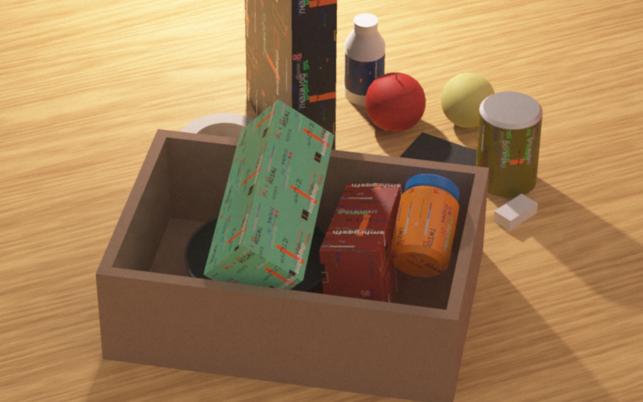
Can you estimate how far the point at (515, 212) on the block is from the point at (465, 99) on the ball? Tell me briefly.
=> I get 0.18 m.
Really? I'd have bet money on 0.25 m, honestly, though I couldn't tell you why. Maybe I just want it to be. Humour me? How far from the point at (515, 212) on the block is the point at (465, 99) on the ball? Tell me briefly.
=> They're about 0.18 m apart.
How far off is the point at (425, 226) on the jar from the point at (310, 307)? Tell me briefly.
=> That's roughly 0.17 m.
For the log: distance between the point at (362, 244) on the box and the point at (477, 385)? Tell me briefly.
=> ~0.2 m
